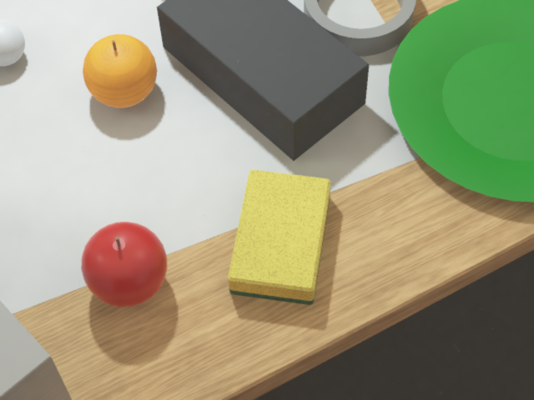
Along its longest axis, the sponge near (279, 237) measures 100 millimeters.
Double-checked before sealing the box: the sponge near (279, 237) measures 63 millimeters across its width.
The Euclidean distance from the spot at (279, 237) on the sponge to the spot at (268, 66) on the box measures 138 millimeters.
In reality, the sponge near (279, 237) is 63 millimeters wide.
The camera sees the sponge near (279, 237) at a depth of 784 millimeters.
